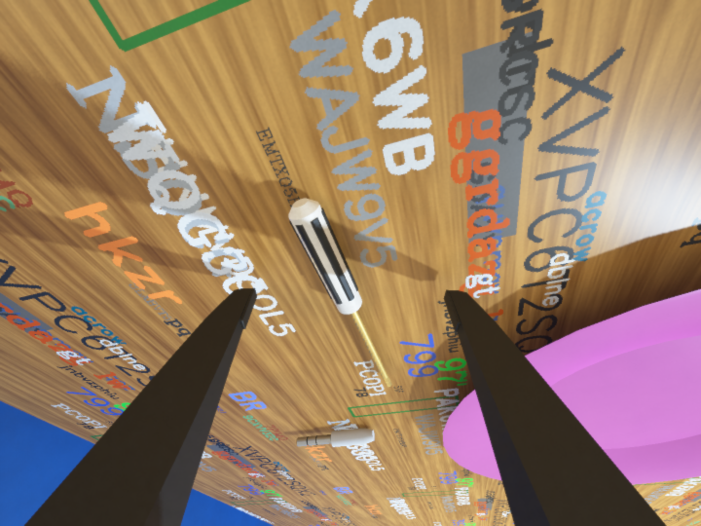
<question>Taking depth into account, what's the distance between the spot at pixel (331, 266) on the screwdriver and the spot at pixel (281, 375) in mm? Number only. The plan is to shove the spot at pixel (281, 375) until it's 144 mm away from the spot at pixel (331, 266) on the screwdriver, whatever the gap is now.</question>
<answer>105</answer>
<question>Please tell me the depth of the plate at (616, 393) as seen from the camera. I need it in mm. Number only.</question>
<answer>178</answer>
